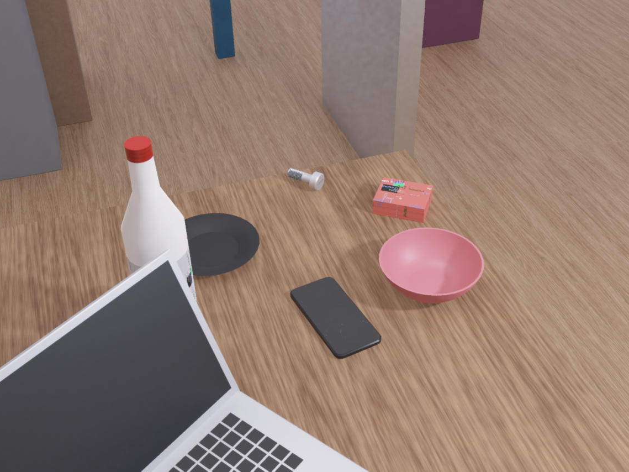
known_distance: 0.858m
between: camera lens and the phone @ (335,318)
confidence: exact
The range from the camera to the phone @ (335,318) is 0.858m.
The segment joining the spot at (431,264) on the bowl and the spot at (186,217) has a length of 0.322m.
